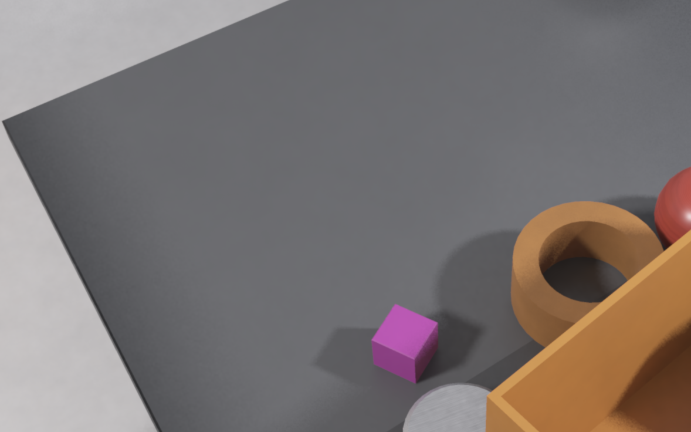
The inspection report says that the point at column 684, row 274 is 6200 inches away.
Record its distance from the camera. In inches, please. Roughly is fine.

6200 inches can't be right. It looks like about 35 inches.

